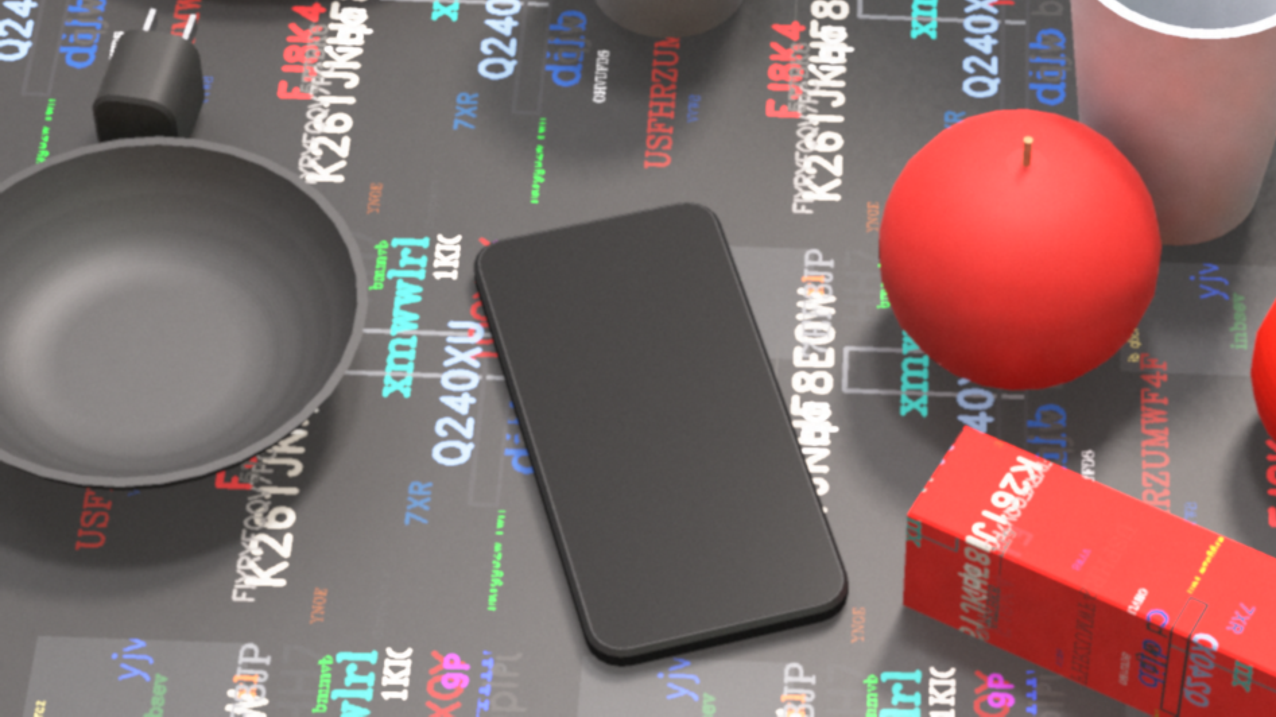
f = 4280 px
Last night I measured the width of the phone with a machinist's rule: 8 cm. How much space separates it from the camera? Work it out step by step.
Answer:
Actual span = 8.0 cm (your figure)
Edge pixels: (532, 470), (782, 393)
Span in pixels = sqrt((782 - 532)^2 + (470 - 393)^2) = 262 px
Distance from the camera = focal length * actual span / span in pixels = 4280 * 8.0 / 262 = 130.7 cm
